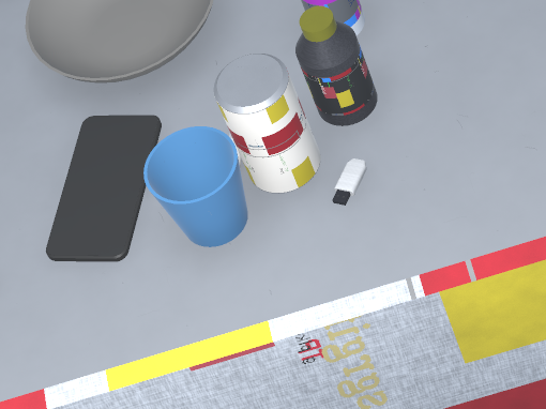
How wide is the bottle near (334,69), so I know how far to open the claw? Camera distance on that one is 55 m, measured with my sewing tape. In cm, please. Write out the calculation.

55 m can't be right, so I'll go by the picture.
Depth ≈ 218.0 cm
Endpoints: (304, 76), (362, 54)
Span in the image = sqrt((362 - 304)^2 + (76 - 54)^2) = 62 px
Focal length ≈ 2500 px
True span = depth * span in the image / focal length = 218.0 * 62 / 2500 = 5.4 cm
